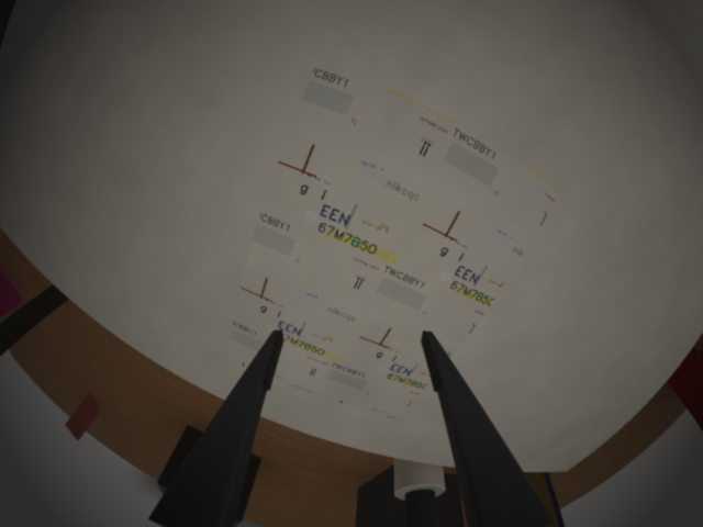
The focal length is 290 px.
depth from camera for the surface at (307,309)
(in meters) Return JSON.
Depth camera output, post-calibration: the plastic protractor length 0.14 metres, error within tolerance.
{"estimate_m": 0.25}
